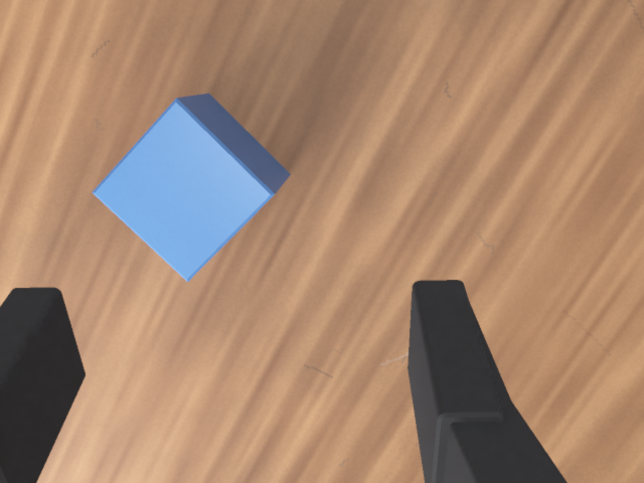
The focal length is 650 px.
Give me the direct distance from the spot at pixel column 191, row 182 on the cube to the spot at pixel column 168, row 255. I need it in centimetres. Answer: 2 cm
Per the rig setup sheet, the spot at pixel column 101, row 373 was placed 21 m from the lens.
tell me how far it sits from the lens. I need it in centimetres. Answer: 21 m can't be right. It looks like about 21.3 cm.
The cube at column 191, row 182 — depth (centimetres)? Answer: 16 cm
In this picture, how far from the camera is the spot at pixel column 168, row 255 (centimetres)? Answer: 16.5 cm
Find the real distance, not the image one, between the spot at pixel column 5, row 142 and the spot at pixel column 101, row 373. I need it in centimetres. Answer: 7.9 cm
